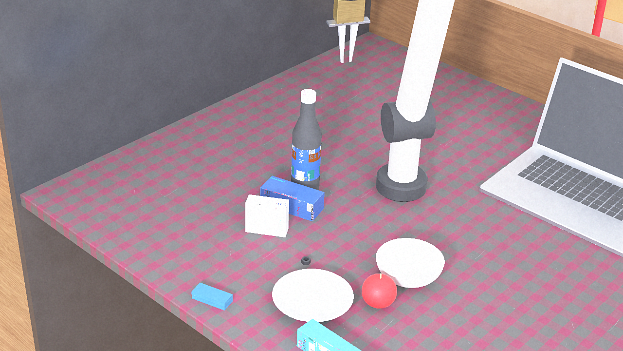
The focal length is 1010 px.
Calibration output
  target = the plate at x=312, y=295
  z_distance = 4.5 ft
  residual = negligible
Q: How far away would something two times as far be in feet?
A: 9
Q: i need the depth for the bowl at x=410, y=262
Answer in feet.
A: 4.7
